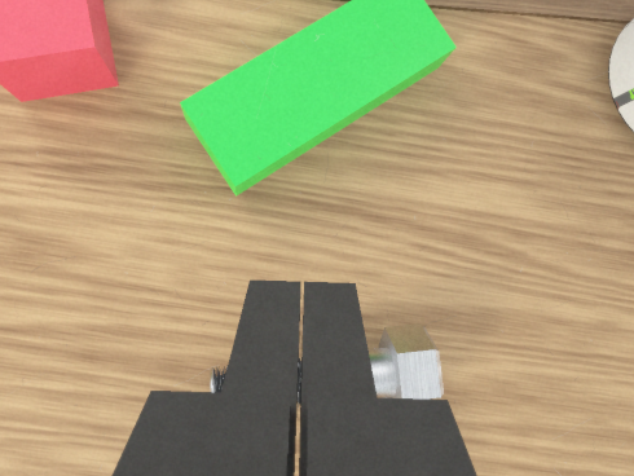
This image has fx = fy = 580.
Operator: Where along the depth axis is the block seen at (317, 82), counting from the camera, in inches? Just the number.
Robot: 9.2
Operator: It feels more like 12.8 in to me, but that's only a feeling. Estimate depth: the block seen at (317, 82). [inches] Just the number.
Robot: 9.2
